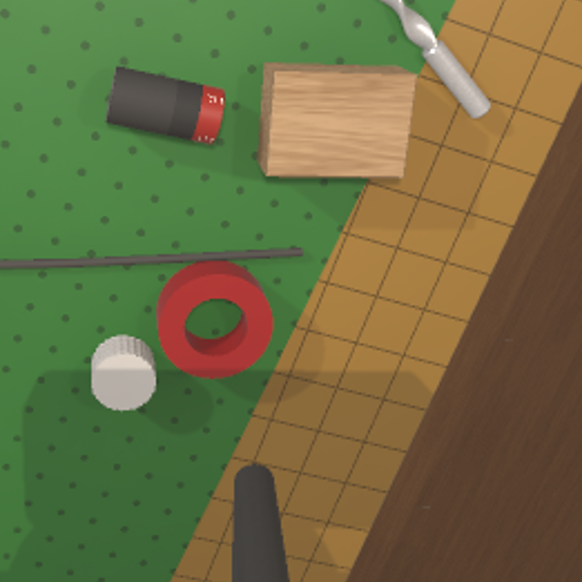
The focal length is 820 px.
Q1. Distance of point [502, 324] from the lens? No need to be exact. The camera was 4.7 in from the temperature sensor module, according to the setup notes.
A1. It's 60 in away.

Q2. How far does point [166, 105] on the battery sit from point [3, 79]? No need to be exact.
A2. They're about 3 in apart.

